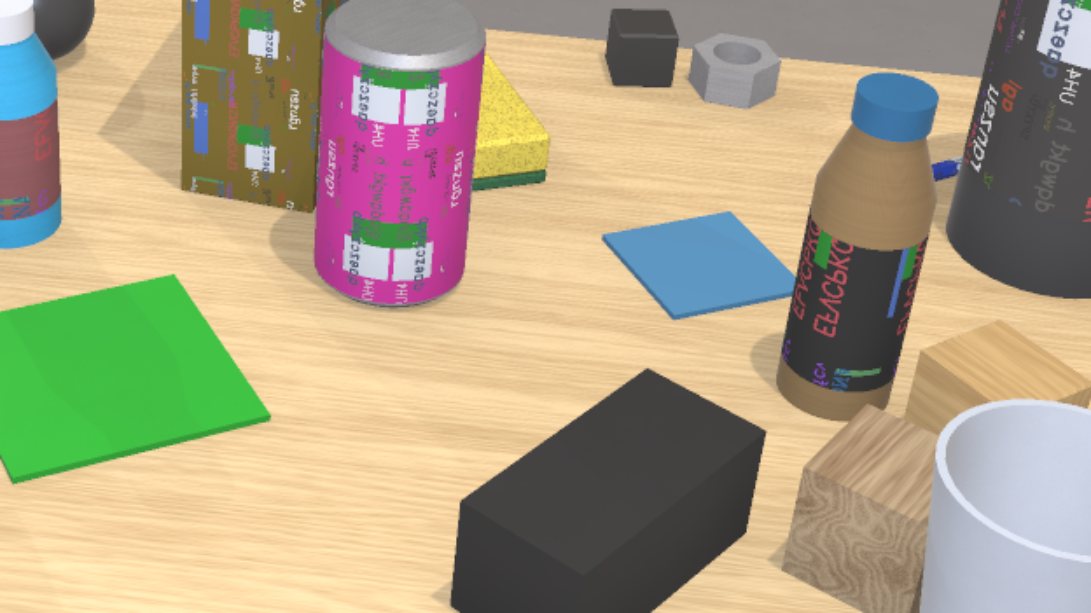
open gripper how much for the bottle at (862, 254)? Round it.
About 4 centimetres across.
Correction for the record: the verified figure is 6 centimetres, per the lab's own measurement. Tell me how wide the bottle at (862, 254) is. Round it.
6 centimetres
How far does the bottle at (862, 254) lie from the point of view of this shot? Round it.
It's 105 centimetres away.
